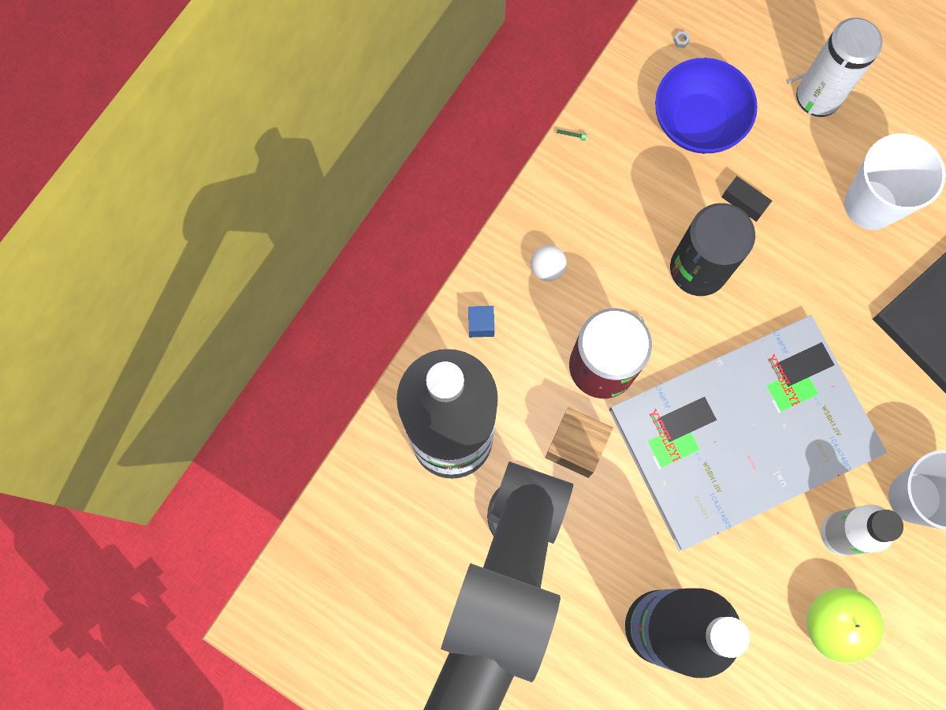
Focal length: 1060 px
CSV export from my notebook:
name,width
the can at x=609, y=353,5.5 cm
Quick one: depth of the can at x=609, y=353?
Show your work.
Physical span ≈ 5.5 cm (given)
Edges: (578, 337), (641, 369)
Span in the image = √((641 - 578)² + (369 - 337)²) = 71 px
Distance = focal length · physical span / span in the image = 1060 · 5.5 / 71 = 82.1 cm
